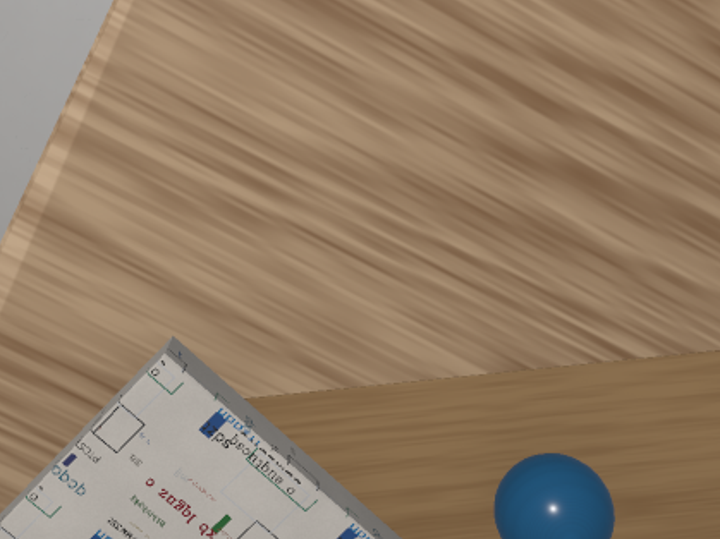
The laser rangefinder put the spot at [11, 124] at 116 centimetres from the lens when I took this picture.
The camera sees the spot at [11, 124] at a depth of 116 centimetres.
